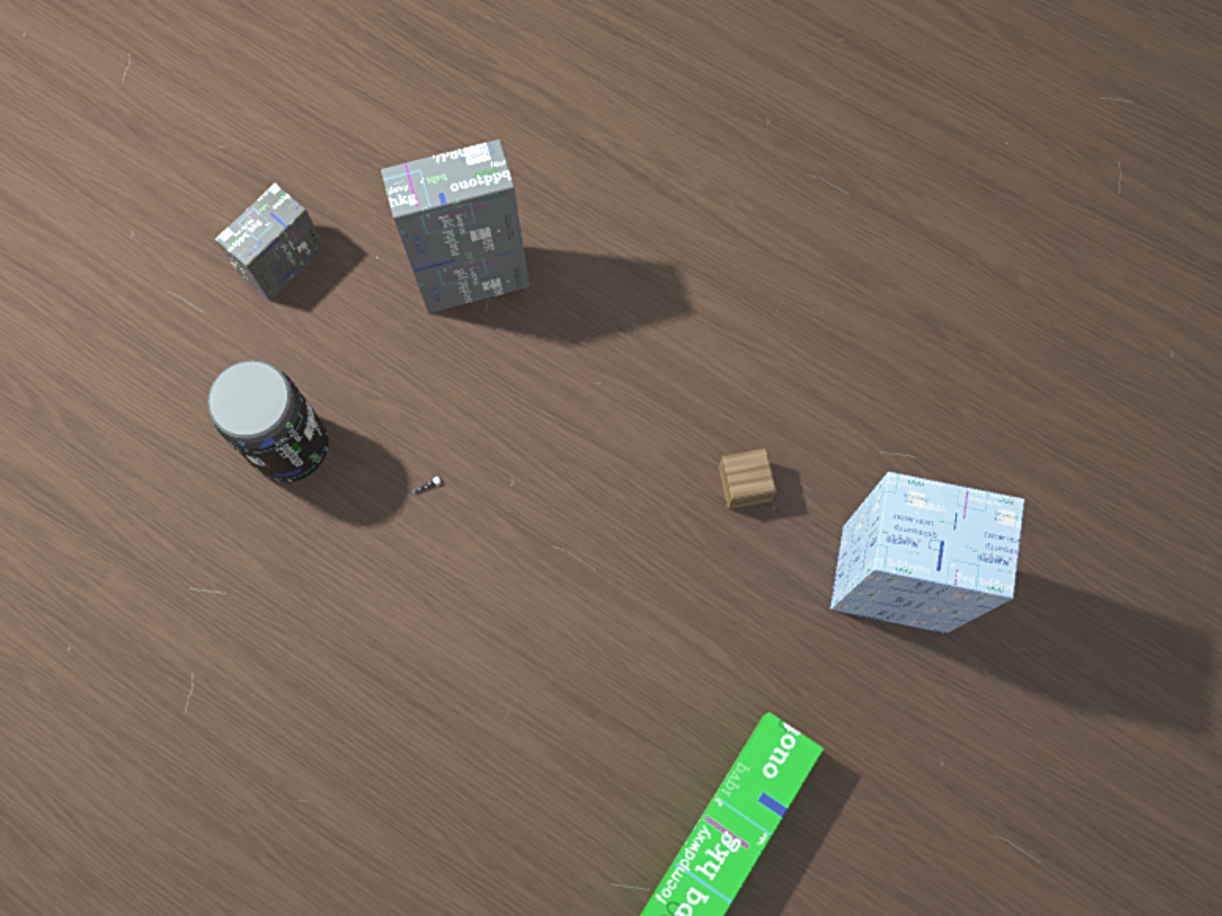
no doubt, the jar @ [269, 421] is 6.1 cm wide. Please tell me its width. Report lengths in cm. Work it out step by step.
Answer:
True span = 6.1 cm (from the question)
So the width is 6.1 cm.
